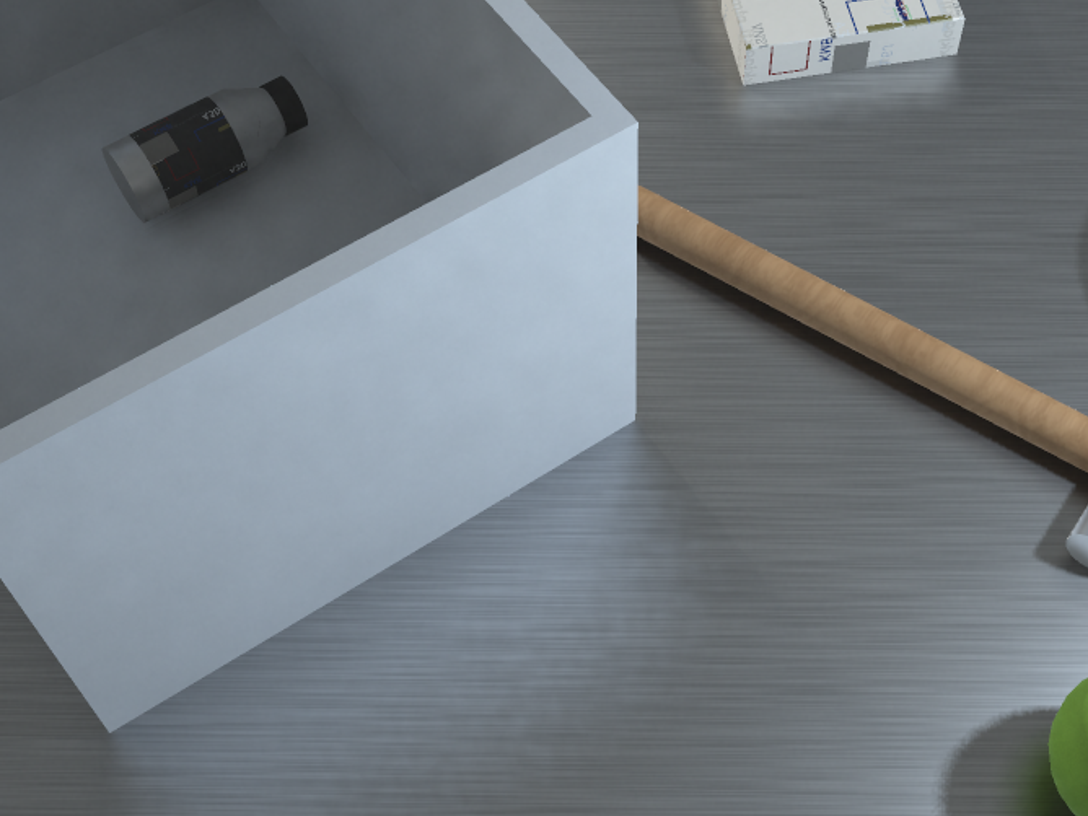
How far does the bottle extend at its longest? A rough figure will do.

11 centimeters

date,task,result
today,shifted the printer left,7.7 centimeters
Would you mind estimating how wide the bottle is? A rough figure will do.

4 centimeters

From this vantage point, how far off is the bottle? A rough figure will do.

90 centimeters

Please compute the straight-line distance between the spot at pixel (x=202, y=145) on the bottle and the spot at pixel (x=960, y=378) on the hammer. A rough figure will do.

42 centimeters

